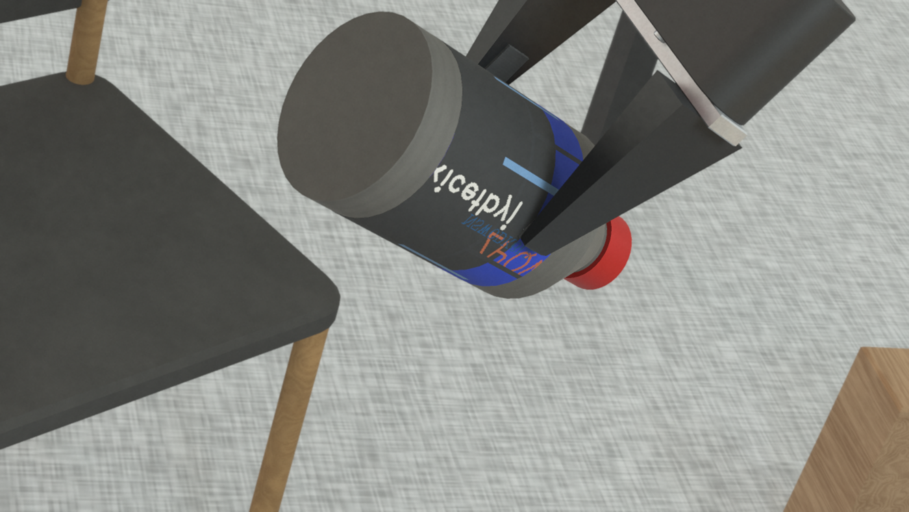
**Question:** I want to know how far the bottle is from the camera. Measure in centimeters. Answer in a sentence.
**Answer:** The bottle has a depth from the camera of 62.3 centimetres.

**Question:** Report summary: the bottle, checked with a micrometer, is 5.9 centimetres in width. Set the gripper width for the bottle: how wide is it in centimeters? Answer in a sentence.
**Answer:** The bottle measures 5.9 centimetres across.

